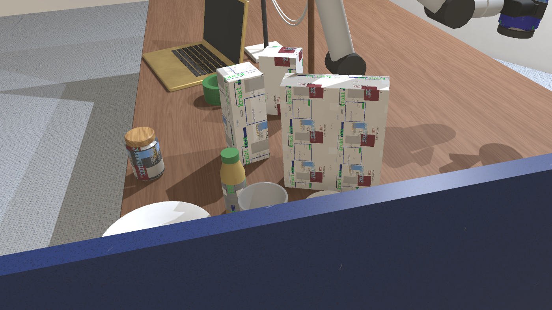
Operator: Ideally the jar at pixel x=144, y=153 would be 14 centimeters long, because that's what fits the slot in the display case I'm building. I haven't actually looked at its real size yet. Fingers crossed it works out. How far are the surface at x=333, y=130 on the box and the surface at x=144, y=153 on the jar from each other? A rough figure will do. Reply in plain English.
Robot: About 37 centimeters apart.
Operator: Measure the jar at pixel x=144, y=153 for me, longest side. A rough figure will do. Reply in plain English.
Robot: Looks like 11 centimeters.
